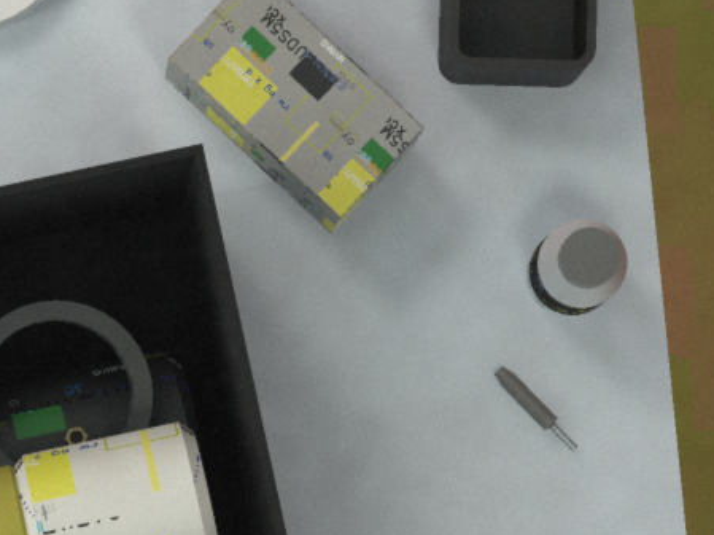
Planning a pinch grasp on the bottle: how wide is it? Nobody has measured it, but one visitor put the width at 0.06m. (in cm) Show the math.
Depth ≈ 224.4 cm
Edge pixels: (546, 238), (606, 298)
Size in pixels = √((606 − 546)² + (298 − 238)²) = 85 px
Focal length ≈ 4410 px
True size = depth × size in pixels / focal length = 224.4 × 85 / 4410 = 4.3 cm
